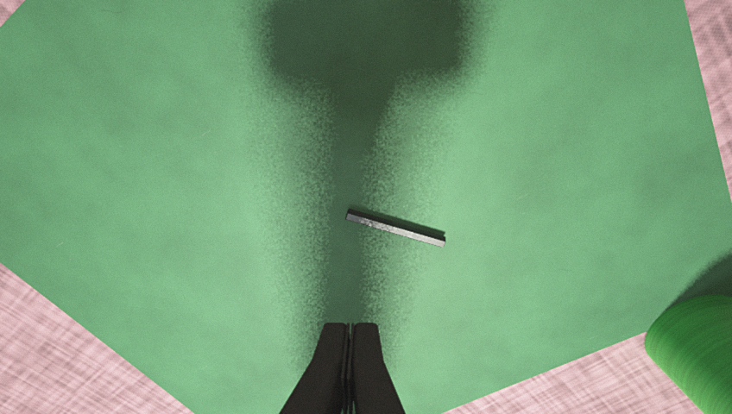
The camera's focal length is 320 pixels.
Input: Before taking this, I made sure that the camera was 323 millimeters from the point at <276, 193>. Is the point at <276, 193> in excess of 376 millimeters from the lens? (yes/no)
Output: no
